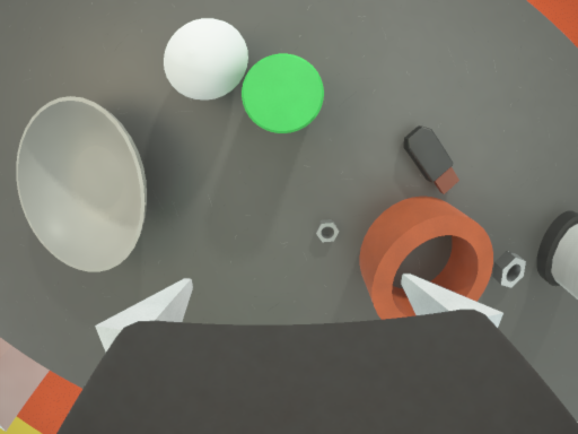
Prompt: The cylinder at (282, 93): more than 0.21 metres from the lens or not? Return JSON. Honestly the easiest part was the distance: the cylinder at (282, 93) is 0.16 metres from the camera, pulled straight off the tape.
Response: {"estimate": false}

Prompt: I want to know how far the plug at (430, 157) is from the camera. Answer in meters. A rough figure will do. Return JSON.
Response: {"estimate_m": 0.21}

